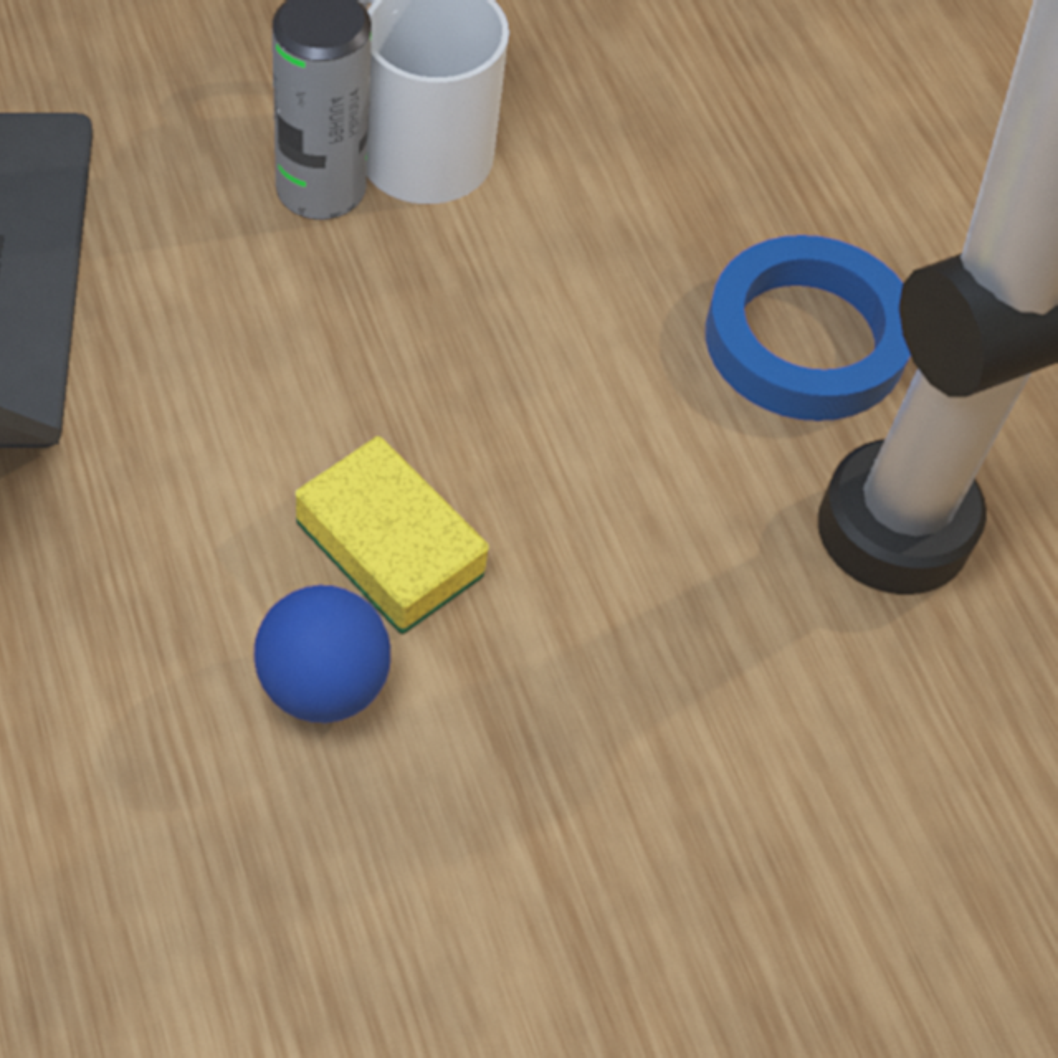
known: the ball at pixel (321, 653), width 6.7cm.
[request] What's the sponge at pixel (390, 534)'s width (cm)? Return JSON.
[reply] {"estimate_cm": 6.4}
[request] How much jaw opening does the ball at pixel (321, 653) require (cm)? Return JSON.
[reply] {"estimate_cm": 6.7}
